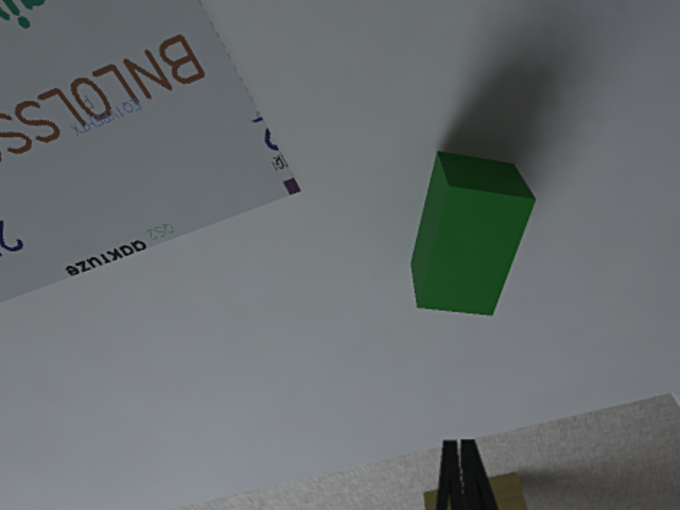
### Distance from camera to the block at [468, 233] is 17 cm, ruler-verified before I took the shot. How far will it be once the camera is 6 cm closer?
That comes to 11 cm.

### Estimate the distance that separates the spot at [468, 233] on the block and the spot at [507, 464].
150 cm

